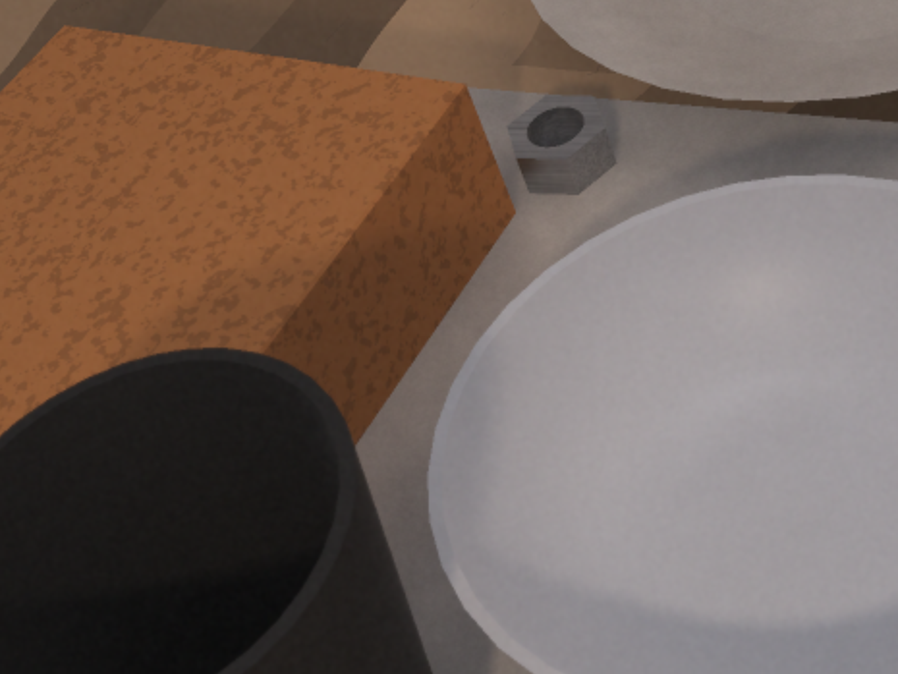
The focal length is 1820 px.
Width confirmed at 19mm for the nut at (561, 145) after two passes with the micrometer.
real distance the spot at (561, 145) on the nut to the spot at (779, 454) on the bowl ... 94mm
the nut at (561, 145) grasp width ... 19mm
